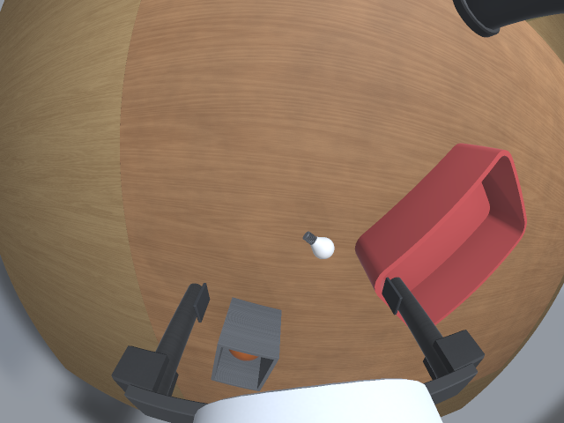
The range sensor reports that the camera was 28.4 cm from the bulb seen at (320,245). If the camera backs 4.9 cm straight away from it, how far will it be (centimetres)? 33.3
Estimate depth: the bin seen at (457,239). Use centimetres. 30
